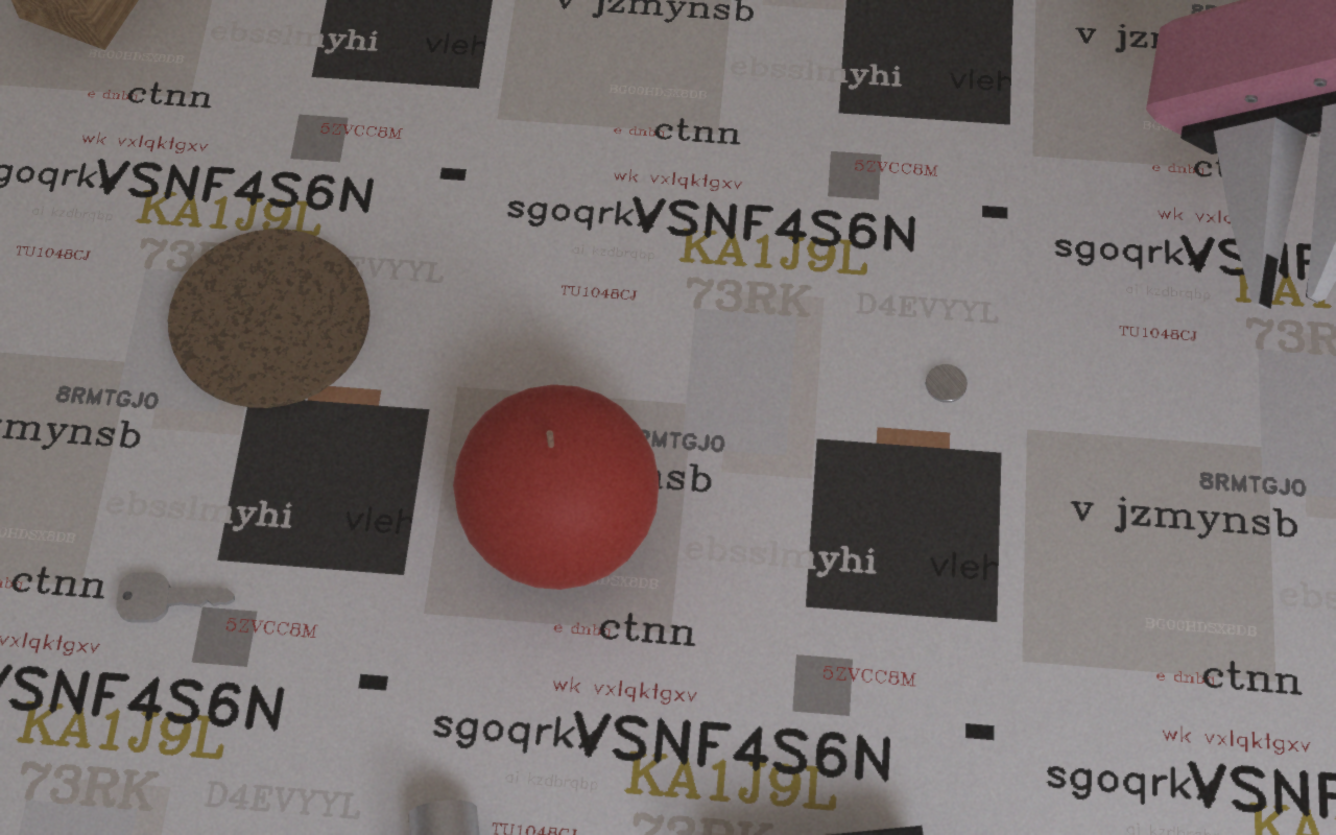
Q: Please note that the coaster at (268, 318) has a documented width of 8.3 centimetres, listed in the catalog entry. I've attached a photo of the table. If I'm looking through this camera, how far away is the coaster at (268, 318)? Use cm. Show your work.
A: Actual span ≈ 8.3 cm (as stated)
Edge pixels: (171, 347), (365, 289)
Span in pixels = √((365 - 171)² + (347 - 289)²) = 202 px
Focal length ≈ 2270 px
Distance = focal length · actual span / span in pixels = 2270 · 8.3 / 202 = 93.3 cm
